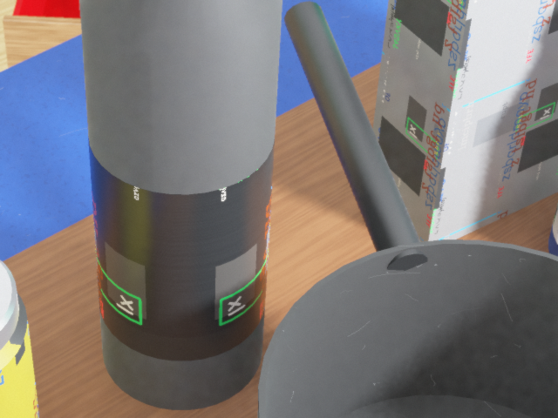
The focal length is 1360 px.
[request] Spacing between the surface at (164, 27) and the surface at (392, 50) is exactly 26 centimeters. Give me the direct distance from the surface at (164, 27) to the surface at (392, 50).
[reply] 26 centimeters
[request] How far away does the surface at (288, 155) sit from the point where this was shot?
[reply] 95.9 centimeters
